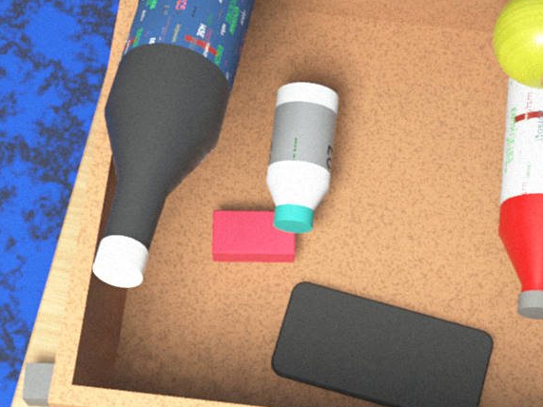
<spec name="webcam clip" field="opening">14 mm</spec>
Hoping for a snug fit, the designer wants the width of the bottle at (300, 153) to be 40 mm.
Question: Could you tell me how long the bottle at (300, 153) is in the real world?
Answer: about 114 mm

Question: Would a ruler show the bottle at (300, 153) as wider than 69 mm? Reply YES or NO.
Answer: NO

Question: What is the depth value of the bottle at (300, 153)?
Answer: about 960 mm

